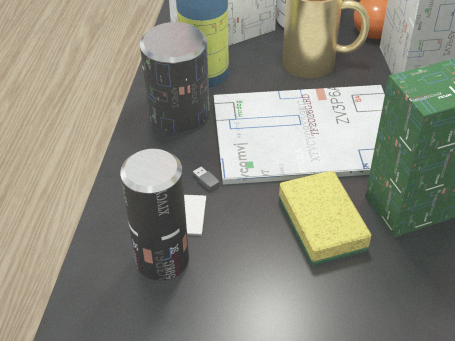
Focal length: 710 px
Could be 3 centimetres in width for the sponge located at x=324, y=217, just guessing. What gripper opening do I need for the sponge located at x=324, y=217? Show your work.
Depth ≈ 71.8 cm
Edges: (295, 231), (352, 202)
Span in pixels = √((352 − 295)² + (231 − 202)²) = 64 px
True span = depth × span in pixels ÷ focal length = 71.8 × 64 ÷ 710 = 6.5 cm
